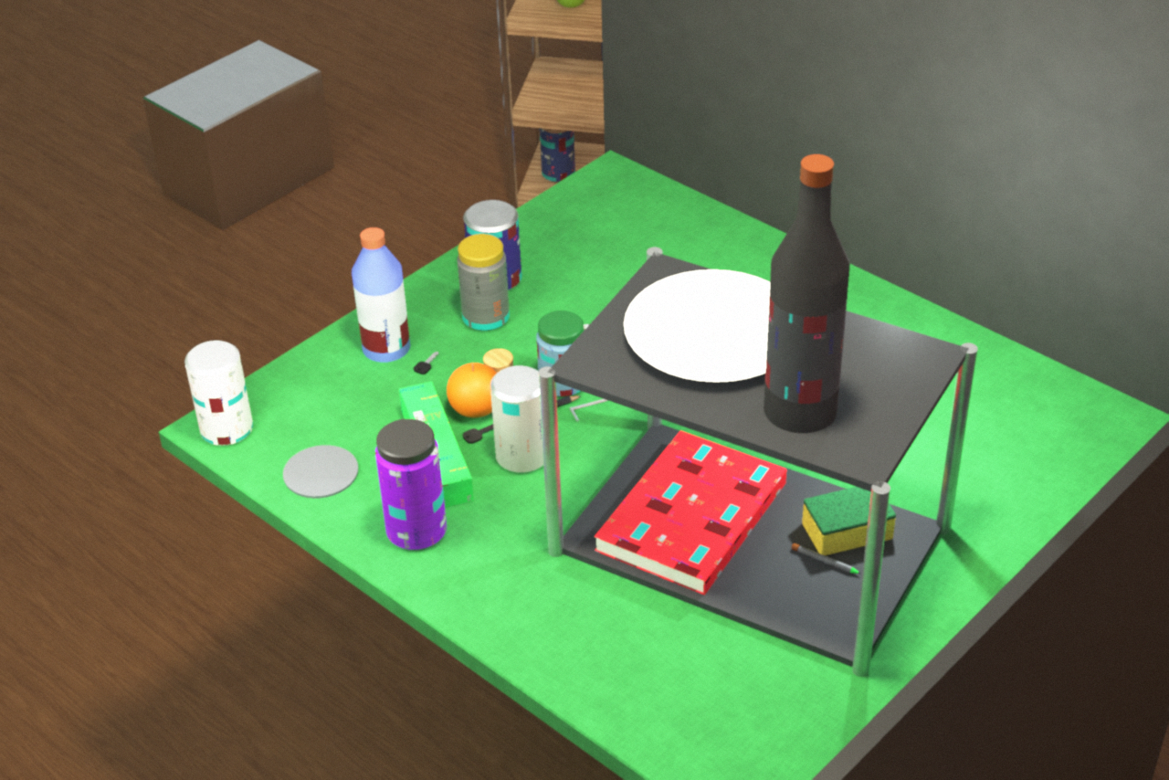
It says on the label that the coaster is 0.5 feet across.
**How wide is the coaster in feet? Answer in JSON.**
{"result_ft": 0.5}

